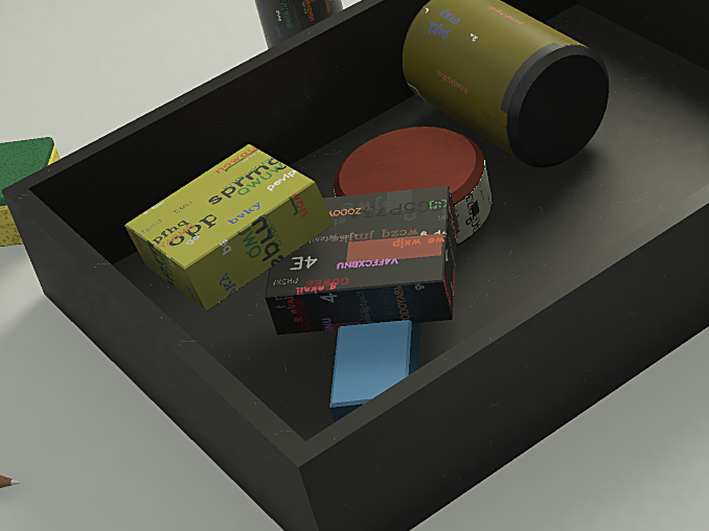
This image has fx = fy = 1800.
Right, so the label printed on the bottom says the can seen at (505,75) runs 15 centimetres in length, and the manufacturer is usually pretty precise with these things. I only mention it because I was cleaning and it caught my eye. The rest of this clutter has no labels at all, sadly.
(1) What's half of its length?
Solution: 7.5 centimetres
